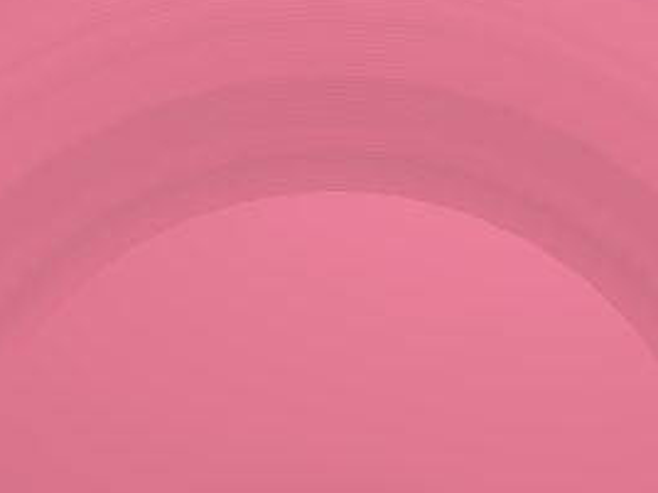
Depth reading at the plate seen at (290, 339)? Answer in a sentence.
The plate seen at (290, 339) sits about 21.1 cm away.
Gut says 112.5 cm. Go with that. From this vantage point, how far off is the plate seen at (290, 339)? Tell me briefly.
Depth: 21.1 cm.
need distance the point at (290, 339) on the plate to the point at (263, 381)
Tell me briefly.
Roughly 0.9 cm in a straight line.
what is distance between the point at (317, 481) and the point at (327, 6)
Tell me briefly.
Somewhere around 8.3 cm.
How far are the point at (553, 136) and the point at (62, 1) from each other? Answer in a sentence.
It's about 8.2 cm.
